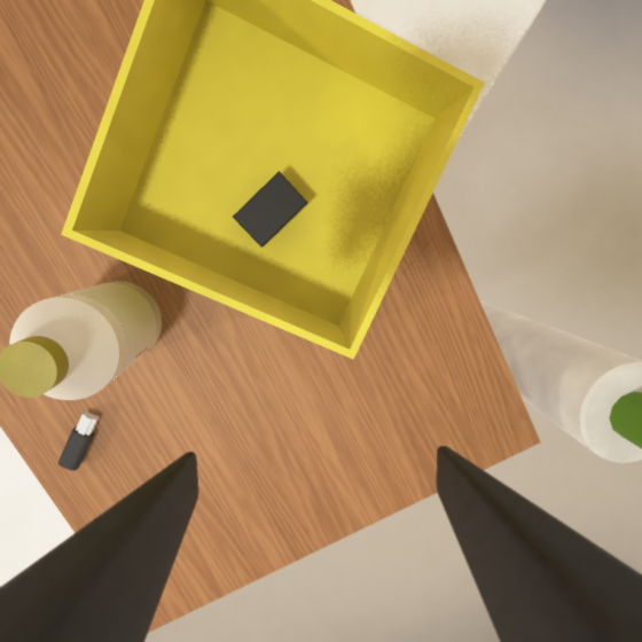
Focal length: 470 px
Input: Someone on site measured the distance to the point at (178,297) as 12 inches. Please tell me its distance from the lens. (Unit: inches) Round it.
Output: 12
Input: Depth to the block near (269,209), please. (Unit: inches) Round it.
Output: 11
